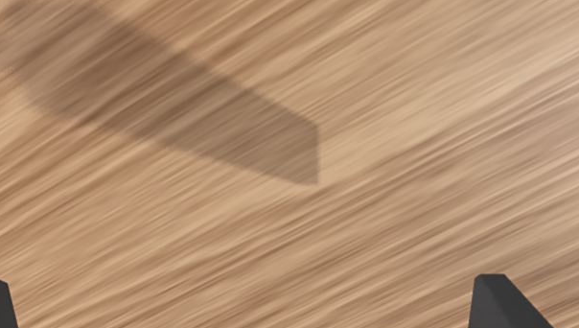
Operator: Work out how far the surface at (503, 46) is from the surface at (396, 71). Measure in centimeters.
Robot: 2.8
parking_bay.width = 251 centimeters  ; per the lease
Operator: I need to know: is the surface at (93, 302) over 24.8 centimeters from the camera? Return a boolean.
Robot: false
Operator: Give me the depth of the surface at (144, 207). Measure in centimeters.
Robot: 16.3
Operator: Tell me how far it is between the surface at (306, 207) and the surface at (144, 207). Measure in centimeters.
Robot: 4.8
